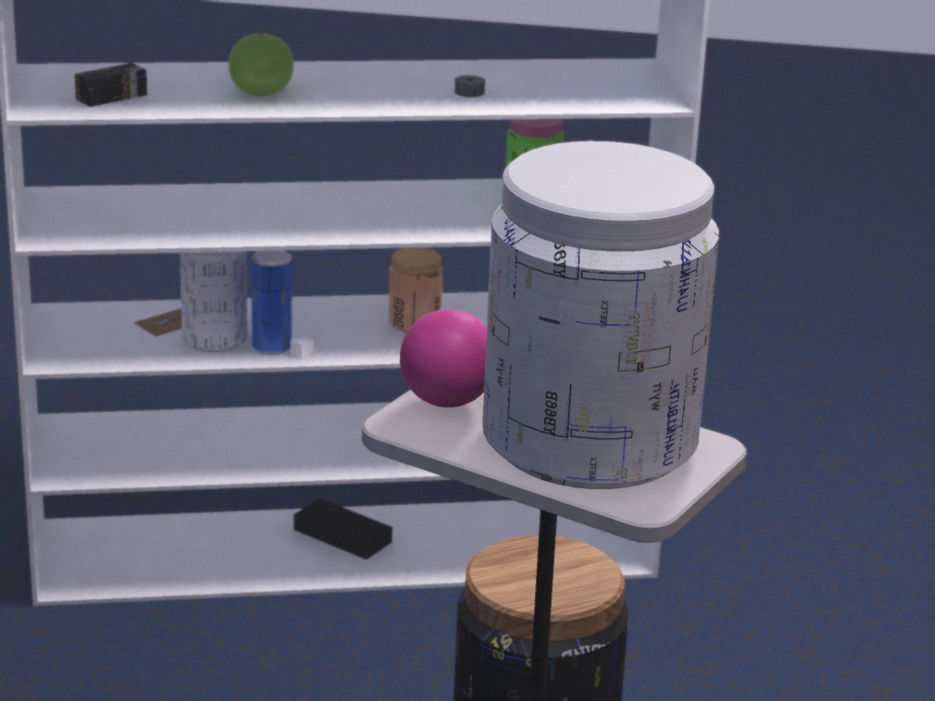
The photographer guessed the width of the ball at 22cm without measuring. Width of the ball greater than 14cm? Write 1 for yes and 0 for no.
0

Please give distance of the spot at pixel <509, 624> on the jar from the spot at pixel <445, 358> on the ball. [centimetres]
21cm

